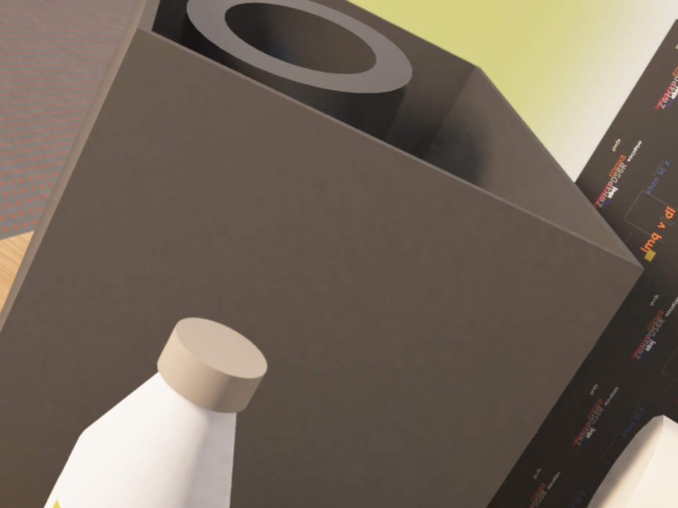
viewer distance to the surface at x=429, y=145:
71 cm
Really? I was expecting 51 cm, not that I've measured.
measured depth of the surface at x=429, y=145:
71 cm
